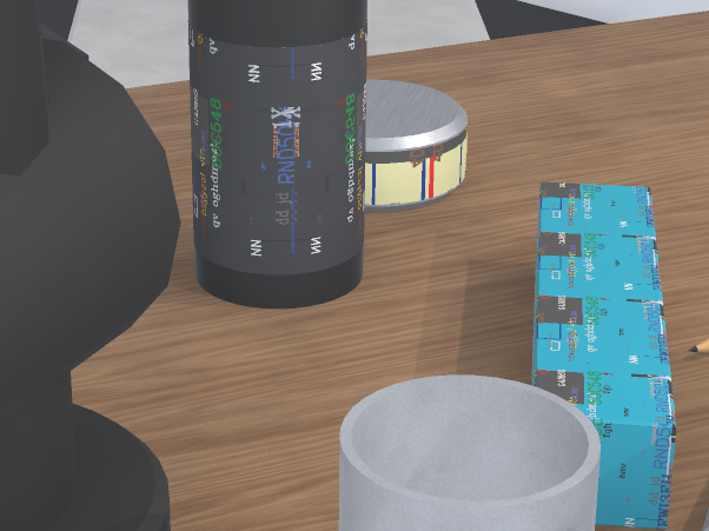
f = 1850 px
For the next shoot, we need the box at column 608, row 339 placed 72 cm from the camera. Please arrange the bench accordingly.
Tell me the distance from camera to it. 63.3 cm
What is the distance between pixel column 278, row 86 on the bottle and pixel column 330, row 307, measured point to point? 9.6 cm
